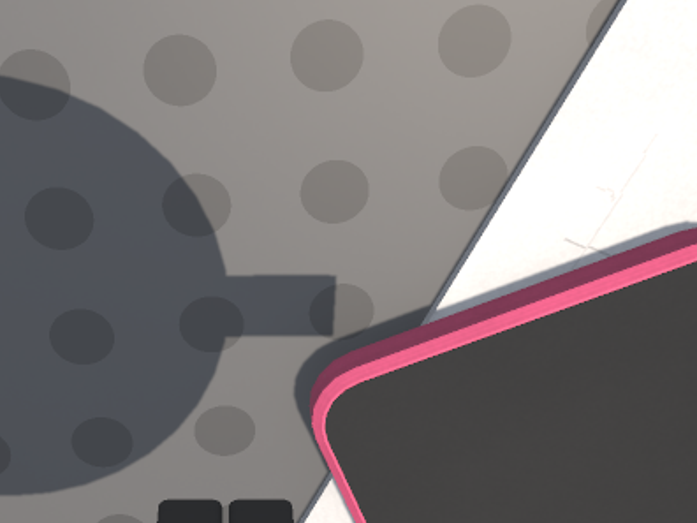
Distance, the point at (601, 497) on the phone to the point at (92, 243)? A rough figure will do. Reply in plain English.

The point at (601, 497) on the phone and the point at (92, 243) are 10 cm apart.

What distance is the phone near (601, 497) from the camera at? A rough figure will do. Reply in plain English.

Measured from the camera, the phone near (601, 497) is 18 cm away.

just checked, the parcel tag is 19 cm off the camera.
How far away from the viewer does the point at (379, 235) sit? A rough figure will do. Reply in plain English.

Relative to the camera, the point at (379, 235) sits at a depth of 16 cm.

